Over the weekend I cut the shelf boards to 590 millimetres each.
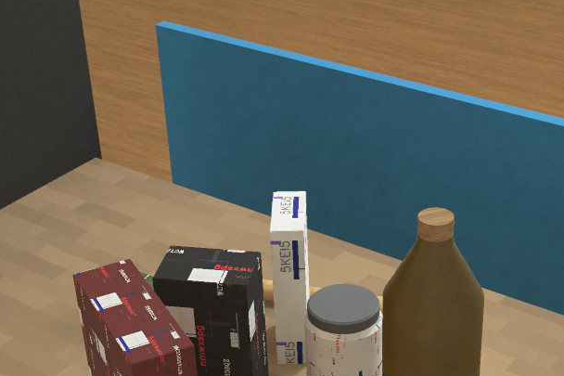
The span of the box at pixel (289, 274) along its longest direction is 193 millimetres.
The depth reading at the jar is 1189 millimetres.
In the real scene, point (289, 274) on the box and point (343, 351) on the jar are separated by 122 millimetres, point to point.
